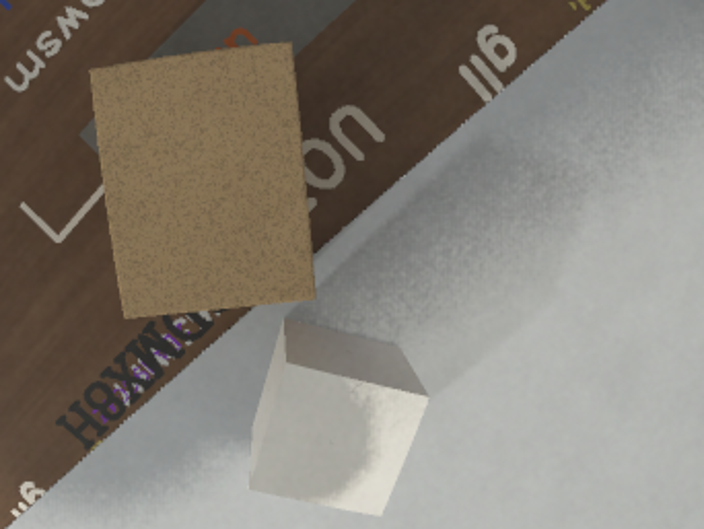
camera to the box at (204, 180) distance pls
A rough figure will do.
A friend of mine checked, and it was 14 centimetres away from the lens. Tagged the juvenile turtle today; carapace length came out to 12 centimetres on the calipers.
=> 14 centimetres
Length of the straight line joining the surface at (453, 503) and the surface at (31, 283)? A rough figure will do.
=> 18 centimetres
